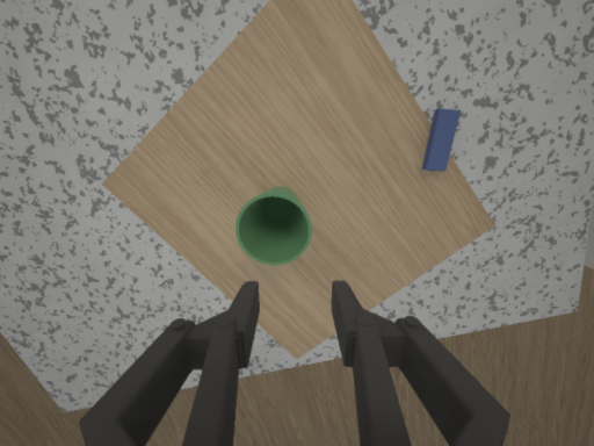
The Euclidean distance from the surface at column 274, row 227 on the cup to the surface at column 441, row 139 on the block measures 8.4 inches.
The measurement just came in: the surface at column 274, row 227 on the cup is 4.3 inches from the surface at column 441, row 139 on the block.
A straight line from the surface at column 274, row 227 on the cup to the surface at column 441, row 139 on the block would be 4.3 inches long.
